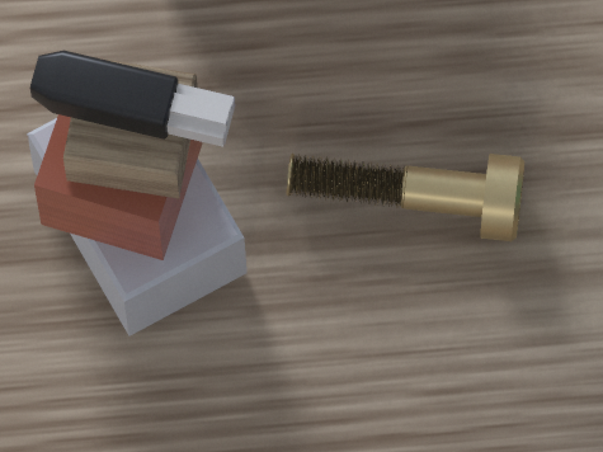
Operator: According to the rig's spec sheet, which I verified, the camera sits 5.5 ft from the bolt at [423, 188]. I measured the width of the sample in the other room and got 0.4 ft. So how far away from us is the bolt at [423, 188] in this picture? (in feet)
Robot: 5.5 ft
